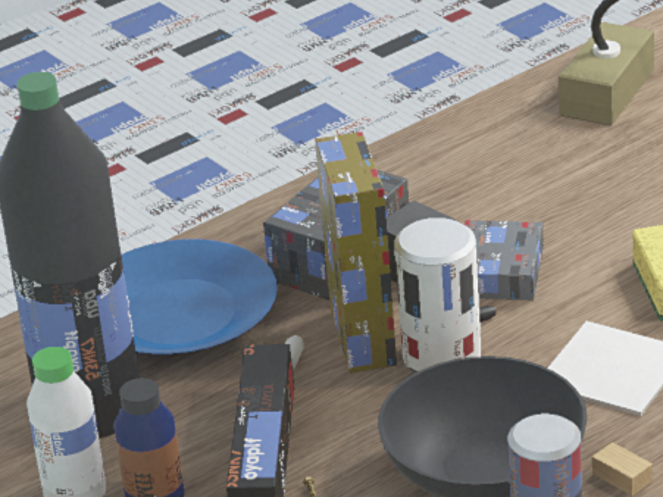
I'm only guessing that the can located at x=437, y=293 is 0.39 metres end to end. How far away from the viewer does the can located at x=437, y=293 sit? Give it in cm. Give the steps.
Real size ≈ 11.8 cm
Edges: (433, 218), (443, 360)
Size in the image = √((443 - 433)² + (360 - 218)²) = 142 px
Focal length ≈ 2610 px
Depth = focal length · real size / size in the image = 2610 · 11.8 / 142 = 216.9 cm
